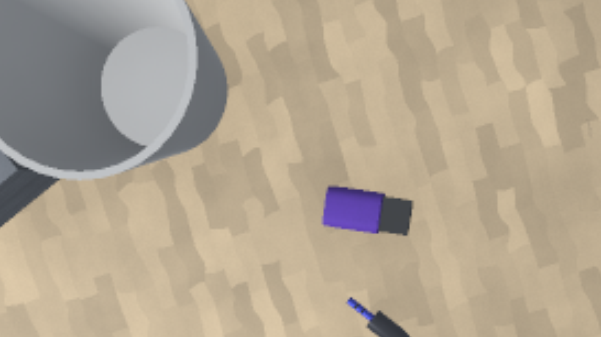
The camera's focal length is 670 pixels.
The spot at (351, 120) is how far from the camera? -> 31 cm
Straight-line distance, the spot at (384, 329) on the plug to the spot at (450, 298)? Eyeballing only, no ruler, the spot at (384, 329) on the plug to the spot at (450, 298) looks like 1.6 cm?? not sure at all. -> 3.4 cm
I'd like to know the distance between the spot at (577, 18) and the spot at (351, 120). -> 11.1 cm
